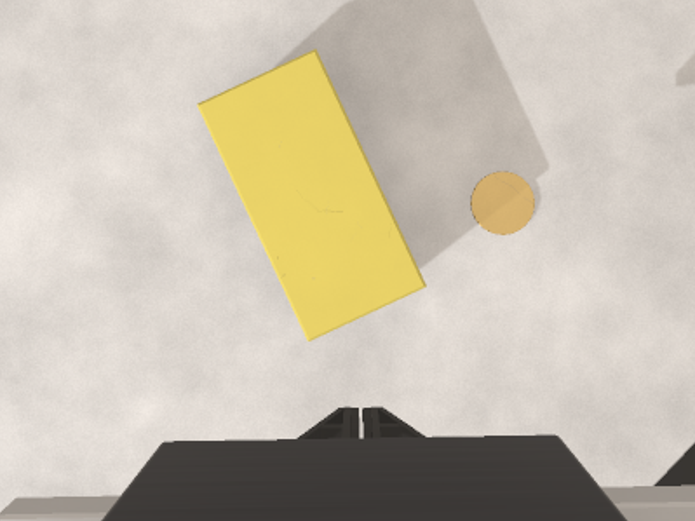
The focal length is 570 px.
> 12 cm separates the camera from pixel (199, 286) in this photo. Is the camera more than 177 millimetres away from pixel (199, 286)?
No
